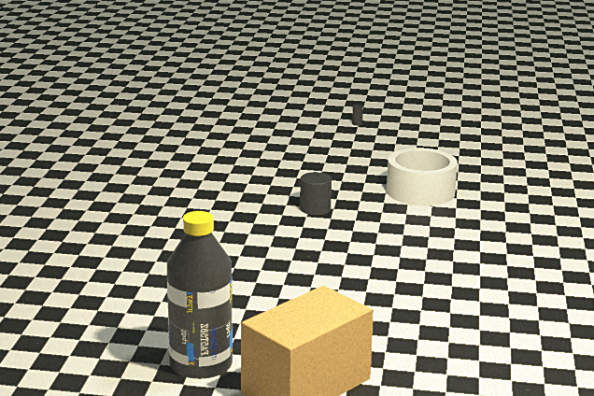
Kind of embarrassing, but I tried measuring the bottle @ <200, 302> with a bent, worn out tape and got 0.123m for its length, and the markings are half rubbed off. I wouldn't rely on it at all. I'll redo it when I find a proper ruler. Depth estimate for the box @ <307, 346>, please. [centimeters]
110.6 centimetres
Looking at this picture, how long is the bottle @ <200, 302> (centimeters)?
17.4 centimetres
